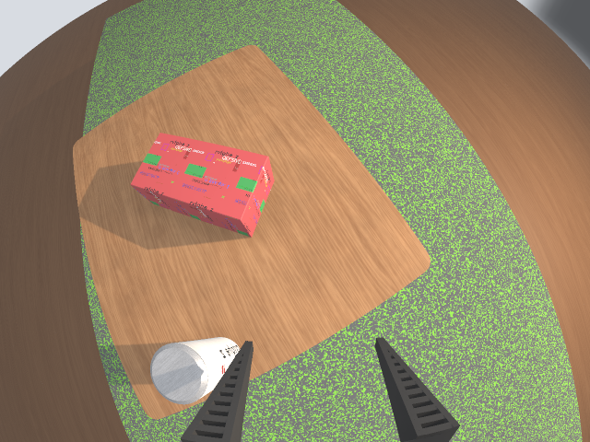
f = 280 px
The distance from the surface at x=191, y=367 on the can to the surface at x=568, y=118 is 2915 mm.
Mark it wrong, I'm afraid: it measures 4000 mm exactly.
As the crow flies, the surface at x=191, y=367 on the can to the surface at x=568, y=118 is 4000 mm.
